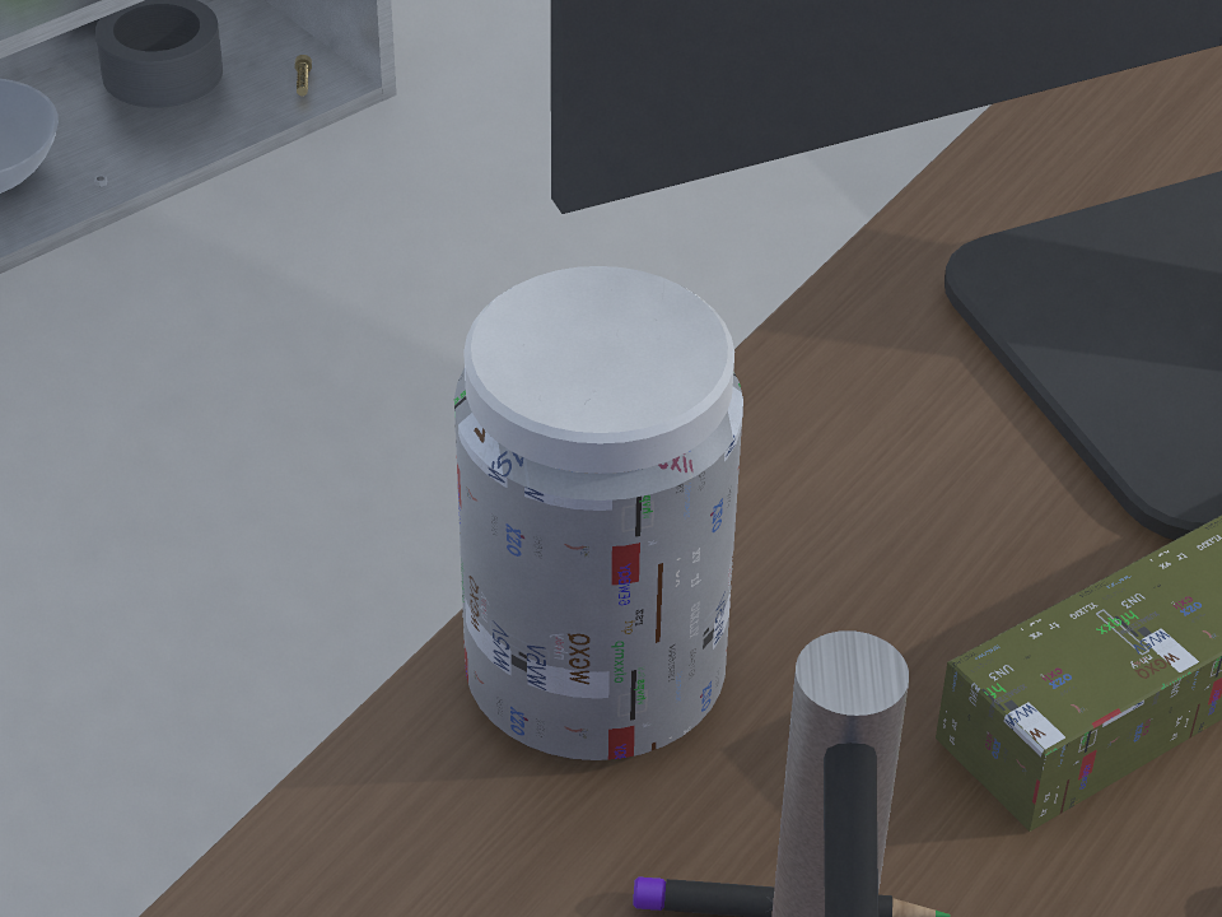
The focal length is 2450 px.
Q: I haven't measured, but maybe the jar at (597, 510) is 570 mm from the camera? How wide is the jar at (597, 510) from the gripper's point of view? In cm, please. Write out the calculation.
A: Depth: about 70.4 cm
Endpoints: (458, 513), (735, 513)
Apparent span = 735 - 458 = 277 px
True span = depth * apparent span / focal length = 70.4 * 277 / 2450 = 8.0 cm
